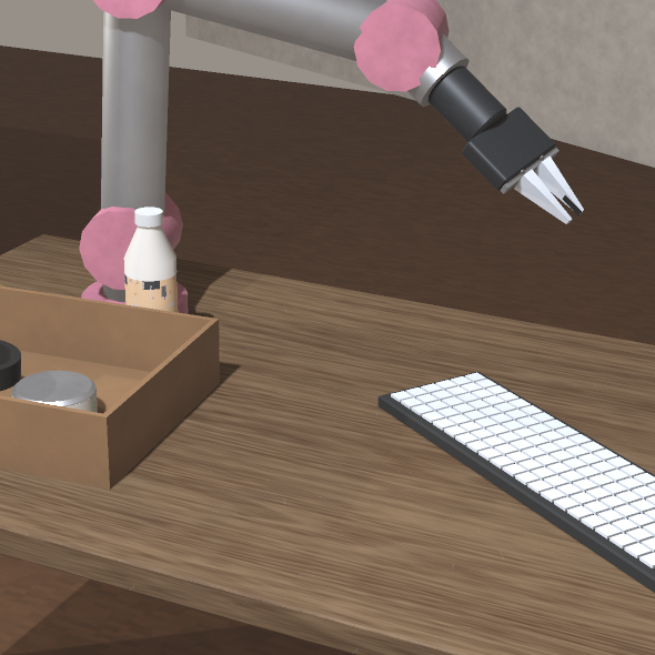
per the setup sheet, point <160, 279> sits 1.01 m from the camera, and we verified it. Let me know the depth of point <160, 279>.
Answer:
1.01 m.
